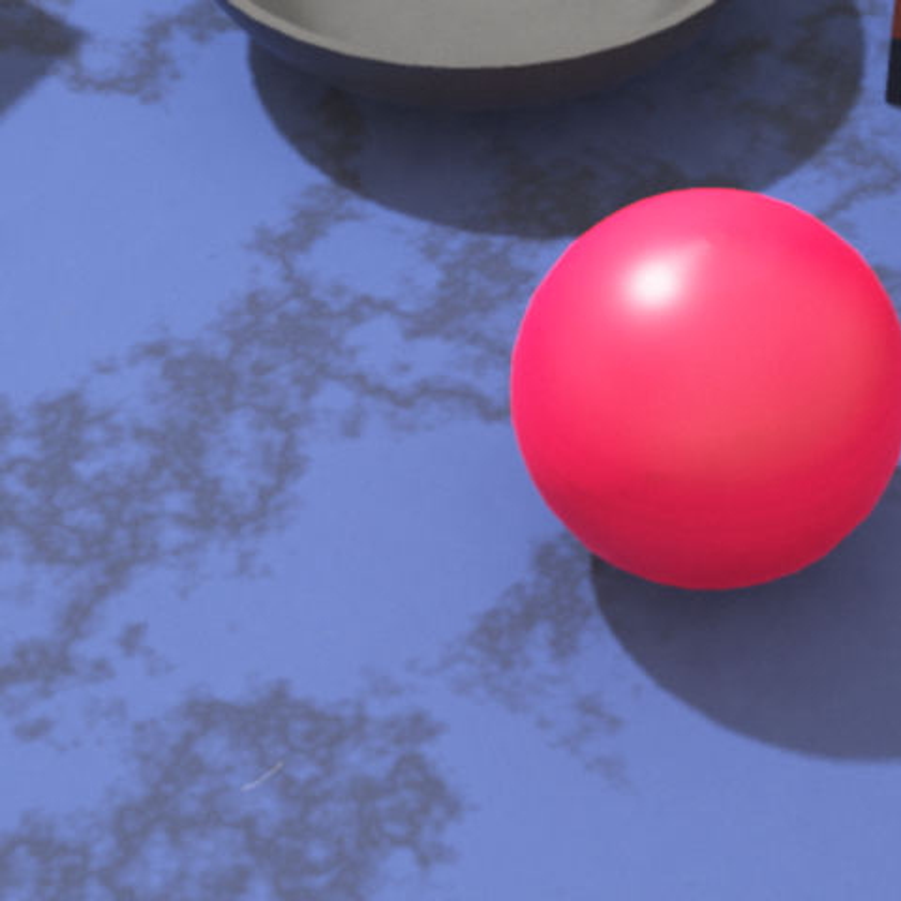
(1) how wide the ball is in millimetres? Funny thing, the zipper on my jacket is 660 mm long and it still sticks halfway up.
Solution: 65 mm
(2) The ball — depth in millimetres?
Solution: 409 mm
